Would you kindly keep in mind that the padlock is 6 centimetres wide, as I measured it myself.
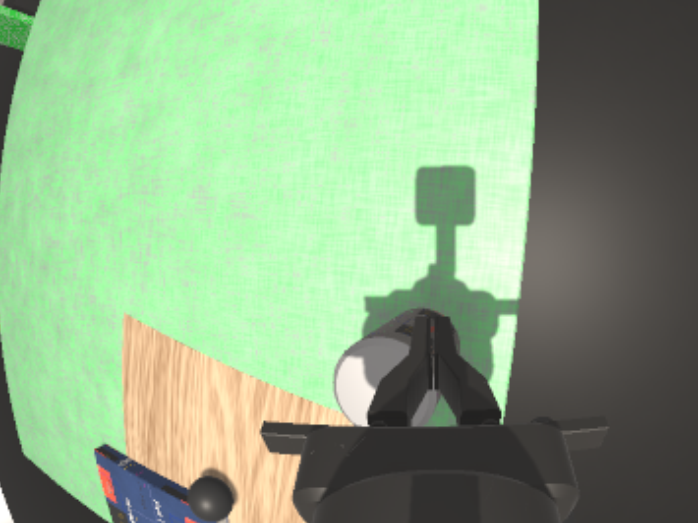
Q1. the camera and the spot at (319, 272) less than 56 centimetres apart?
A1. Yes.

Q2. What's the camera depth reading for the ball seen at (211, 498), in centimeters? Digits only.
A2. 41

